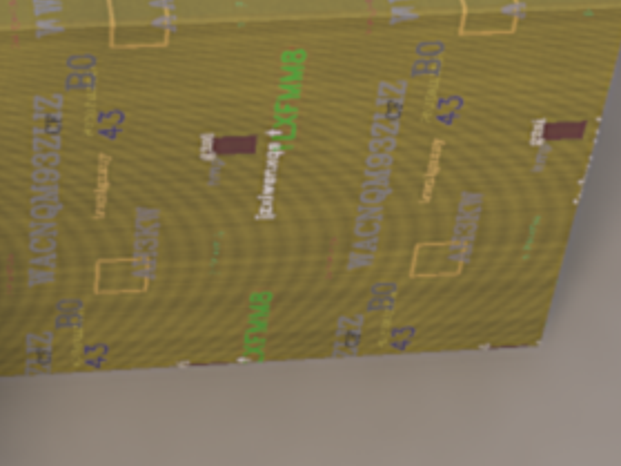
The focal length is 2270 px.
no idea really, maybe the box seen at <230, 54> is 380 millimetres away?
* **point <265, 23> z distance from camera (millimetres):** 327
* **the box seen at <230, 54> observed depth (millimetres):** 330
